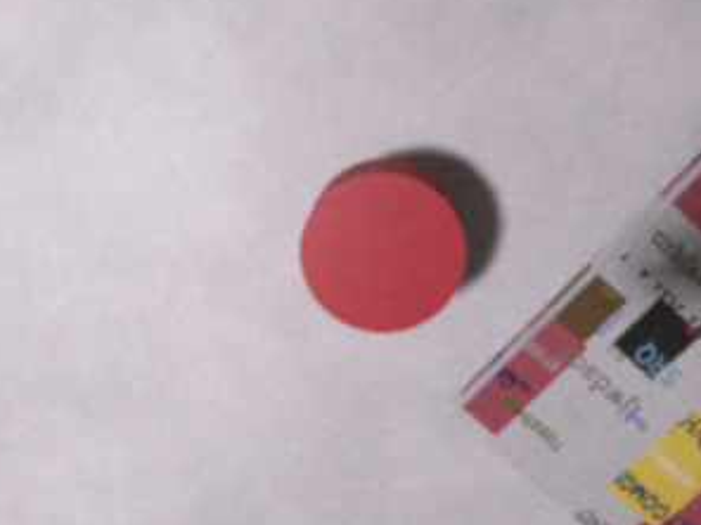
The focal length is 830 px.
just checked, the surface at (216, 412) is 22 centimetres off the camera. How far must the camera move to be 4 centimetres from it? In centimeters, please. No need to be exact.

18 centimetres

